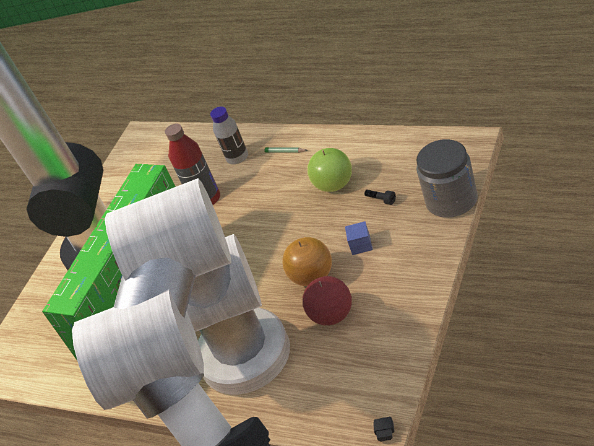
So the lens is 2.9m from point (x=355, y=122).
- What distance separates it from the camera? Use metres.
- Depth: 2.9m.
